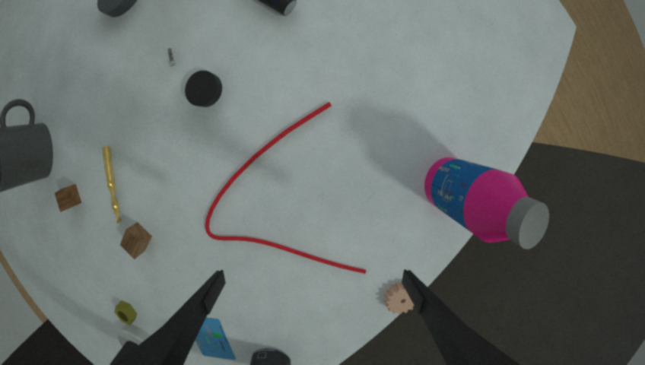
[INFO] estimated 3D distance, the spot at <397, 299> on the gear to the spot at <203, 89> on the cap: 281 mm
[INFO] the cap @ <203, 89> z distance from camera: 186 mm
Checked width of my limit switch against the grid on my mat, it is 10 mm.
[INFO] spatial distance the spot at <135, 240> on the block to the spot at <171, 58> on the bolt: 190 mm
